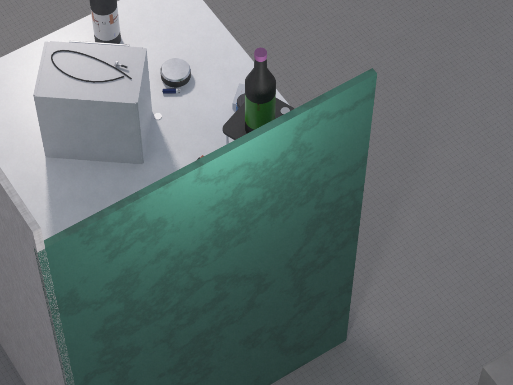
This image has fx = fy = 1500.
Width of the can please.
Roughly 0.08 m.

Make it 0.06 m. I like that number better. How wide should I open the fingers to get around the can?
0.08 m or so.

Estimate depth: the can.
Maybe 4.2 m.

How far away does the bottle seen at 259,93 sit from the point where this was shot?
Approximately 3.6 m.

